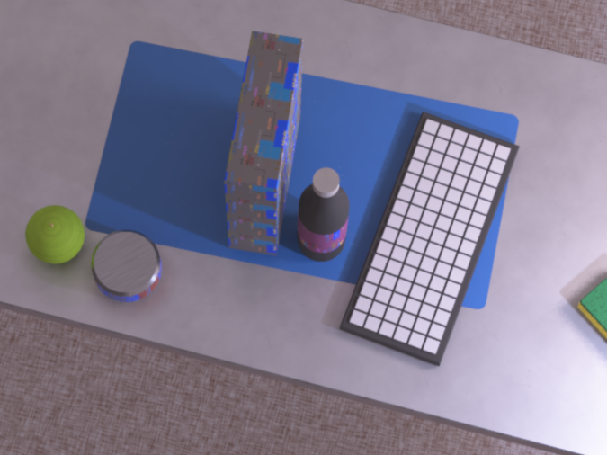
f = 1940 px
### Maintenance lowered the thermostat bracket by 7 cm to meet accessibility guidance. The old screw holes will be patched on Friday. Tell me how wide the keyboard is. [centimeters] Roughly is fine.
Approximately 13 cm.

